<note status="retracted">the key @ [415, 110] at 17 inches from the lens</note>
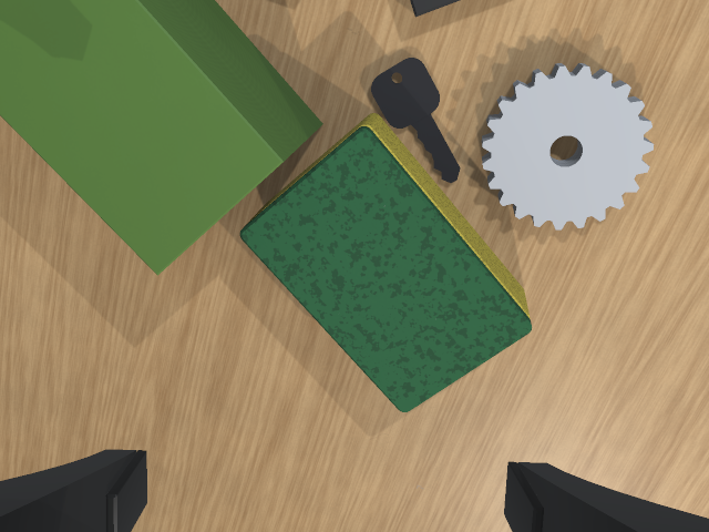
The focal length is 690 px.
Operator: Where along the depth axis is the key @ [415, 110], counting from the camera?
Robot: 9.6 inches
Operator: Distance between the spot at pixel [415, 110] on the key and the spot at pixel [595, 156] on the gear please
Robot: 2.5 inches
